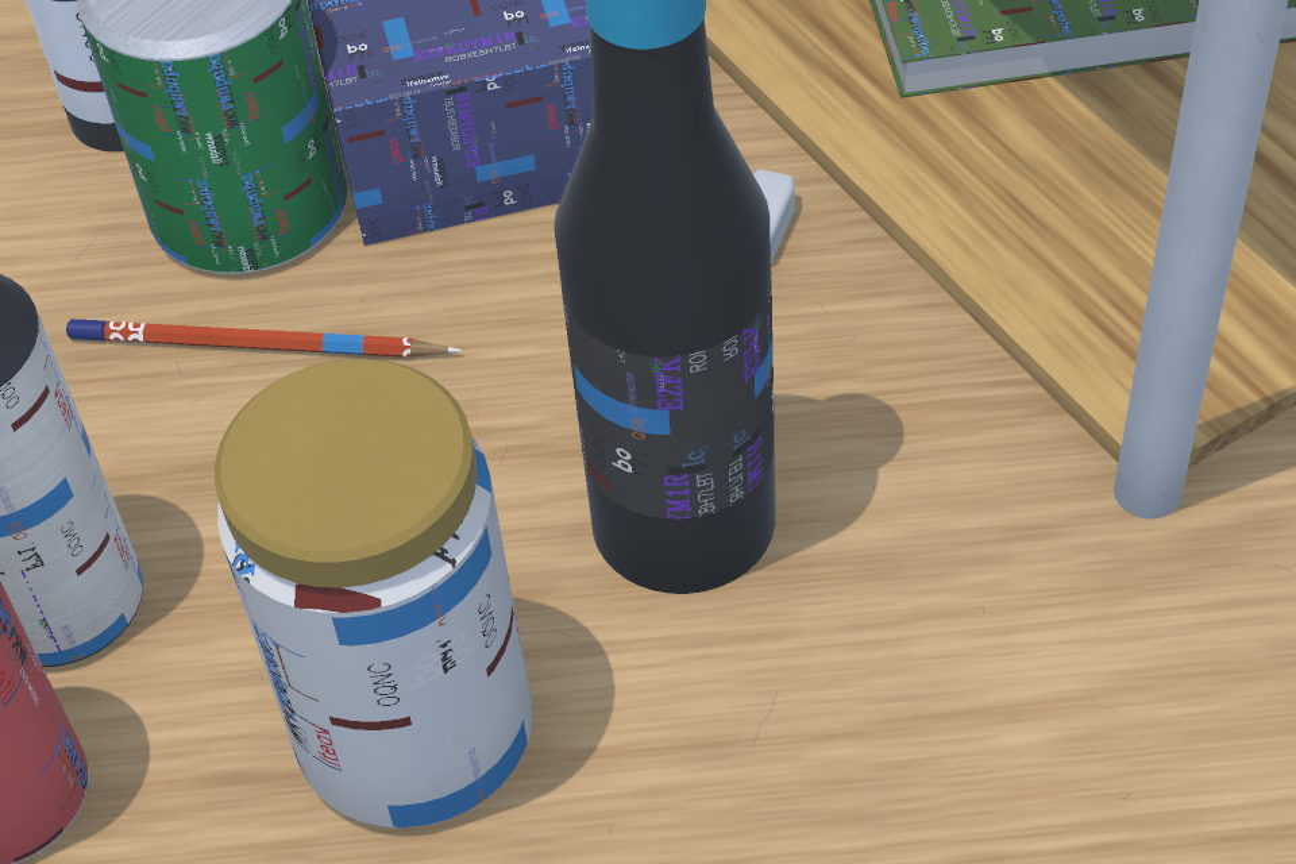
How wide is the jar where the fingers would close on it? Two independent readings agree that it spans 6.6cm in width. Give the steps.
Physical size = 6.6 cm (as stated)
Answer: 6.6 cm
